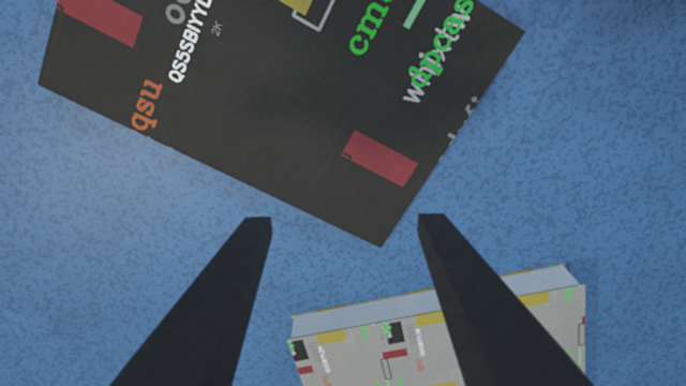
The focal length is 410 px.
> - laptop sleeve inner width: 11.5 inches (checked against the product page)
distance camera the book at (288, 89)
About 8.5 inches
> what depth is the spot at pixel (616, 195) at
About 10 inches
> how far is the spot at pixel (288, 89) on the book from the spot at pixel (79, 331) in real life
About 9.3 inches
